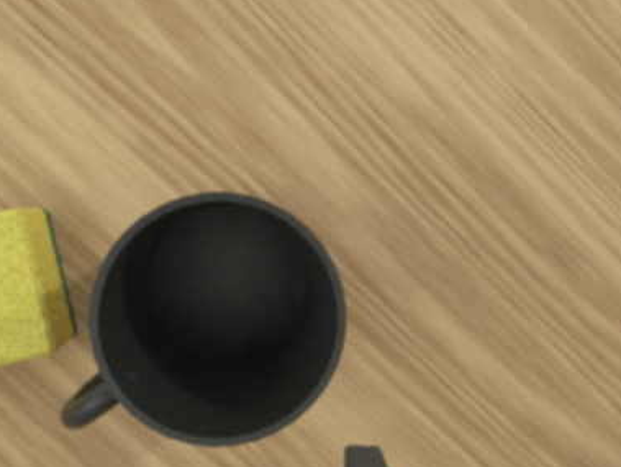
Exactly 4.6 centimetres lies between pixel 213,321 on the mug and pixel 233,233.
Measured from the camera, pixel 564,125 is 31.6 centimetres away.
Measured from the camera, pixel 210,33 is 29.4 centimetres away.
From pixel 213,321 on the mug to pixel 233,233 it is 4.6 centimetres.
